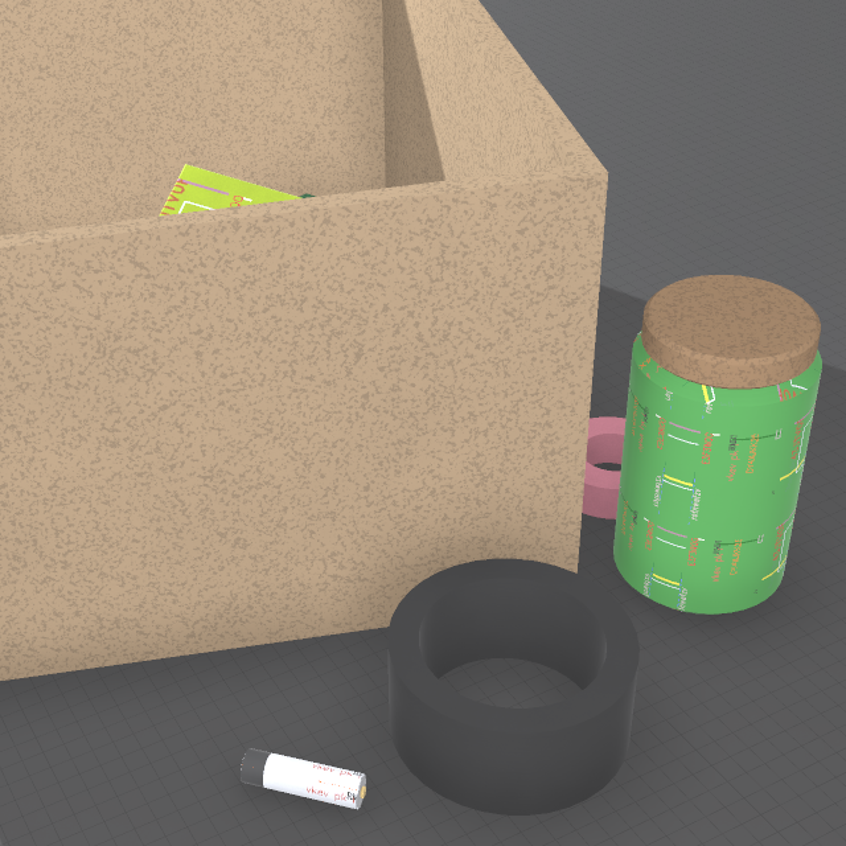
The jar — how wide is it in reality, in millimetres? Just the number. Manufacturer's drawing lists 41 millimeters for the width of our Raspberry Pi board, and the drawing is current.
75
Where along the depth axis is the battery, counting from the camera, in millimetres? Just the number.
597
